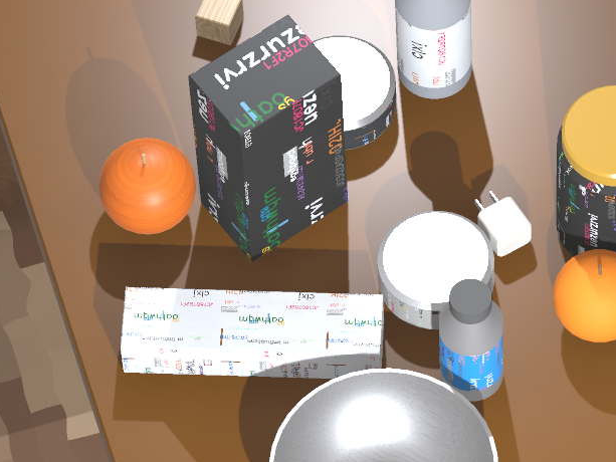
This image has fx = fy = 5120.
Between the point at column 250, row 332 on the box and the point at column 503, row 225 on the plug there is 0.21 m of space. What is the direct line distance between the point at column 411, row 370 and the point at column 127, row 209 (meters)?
0.24 m.
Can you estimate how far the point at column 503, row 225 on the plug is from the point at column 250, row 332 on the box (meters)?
0.21 m.
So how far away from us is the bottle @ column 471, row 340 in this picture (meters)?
3.69 m.
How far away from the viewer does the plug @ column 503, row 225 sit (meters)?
3.8 m.
